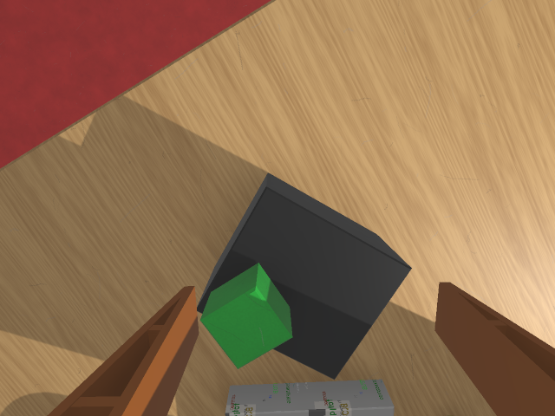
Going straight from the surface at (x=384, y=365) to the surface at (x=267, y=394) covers 8.8 centimeters.
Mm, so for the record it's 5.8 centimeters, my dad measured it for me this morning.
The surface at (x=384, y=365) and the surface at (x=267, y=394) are 5.8 centimeters apart.
